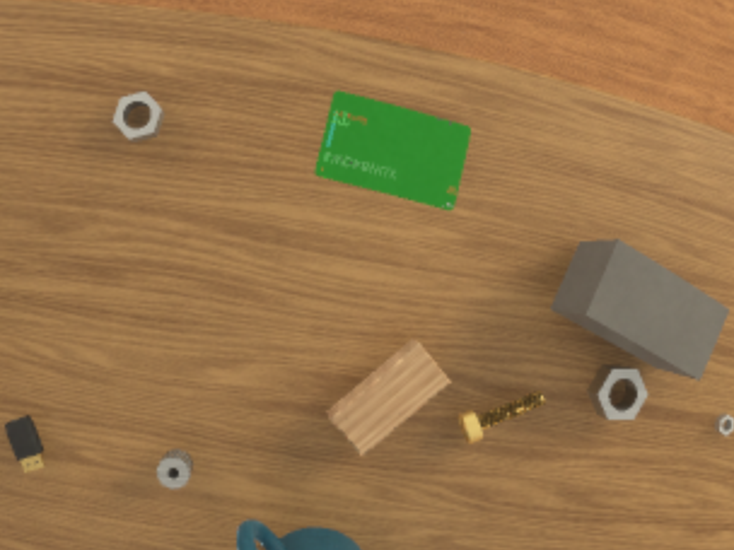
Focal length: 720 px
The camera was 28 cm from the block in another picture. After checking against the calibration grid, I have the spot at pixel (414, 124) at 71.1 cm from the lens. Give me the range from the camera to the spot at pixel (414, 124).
71.1 cm
